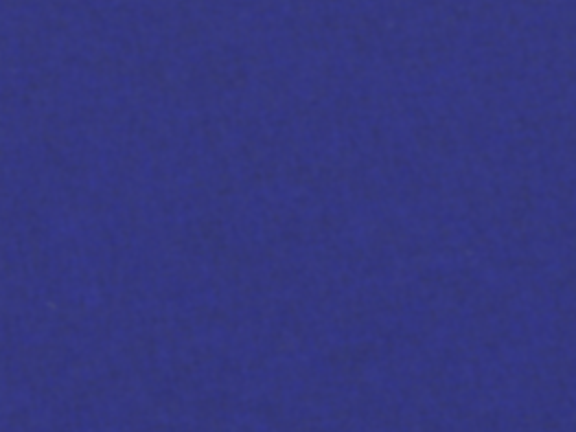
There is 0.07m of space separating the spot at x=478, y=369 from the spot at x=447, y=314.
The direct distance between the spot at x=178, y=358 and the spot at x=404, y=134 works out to 0.34m.
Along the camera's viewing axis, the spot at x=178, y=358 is 2.46m out.
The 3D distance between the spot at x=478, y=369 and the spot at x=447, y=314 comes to 0.07m.
